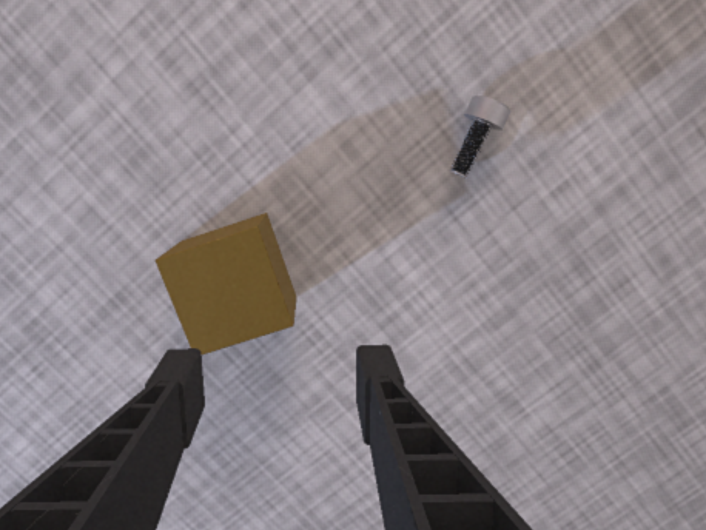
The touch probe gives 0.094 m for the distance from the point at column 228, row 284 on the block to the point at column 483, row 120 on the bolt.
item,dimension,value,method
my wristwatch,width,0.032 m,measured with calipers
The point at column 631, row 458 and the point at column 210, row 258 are 0.178 m apart.
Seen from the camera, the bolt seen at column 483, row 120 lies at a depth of 0.173 m.
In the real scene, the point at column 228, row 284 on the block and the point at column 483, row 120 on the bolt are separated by 0.094 m, point to point.
